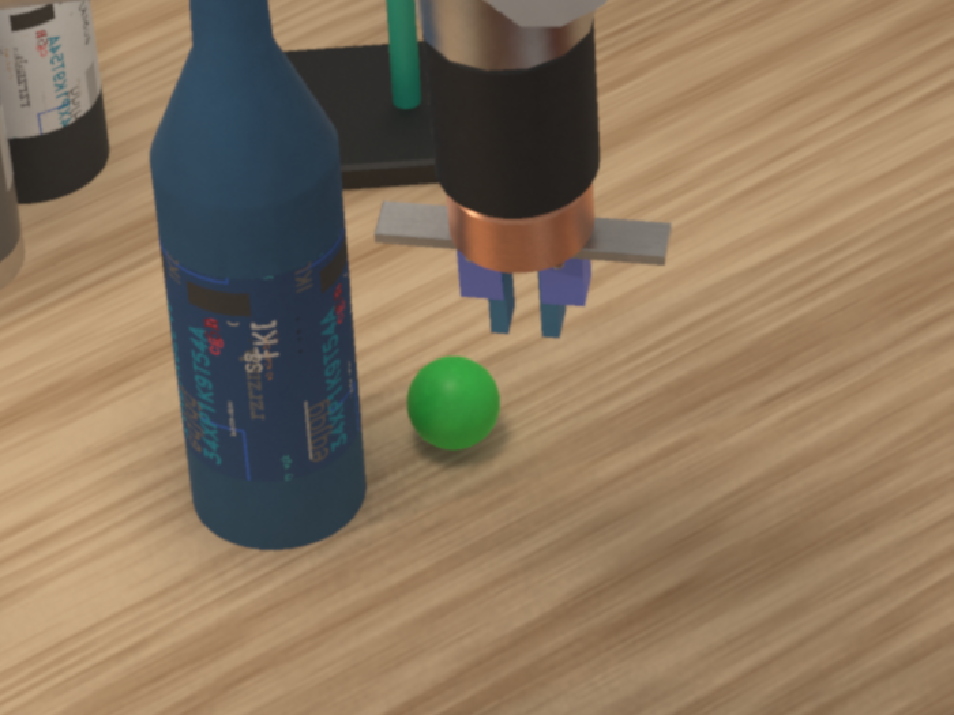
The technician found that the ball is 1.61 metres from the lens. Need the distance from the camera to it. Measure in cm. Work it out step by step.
Depth = 161.0 cm, as given
Answer: 161.0 cm
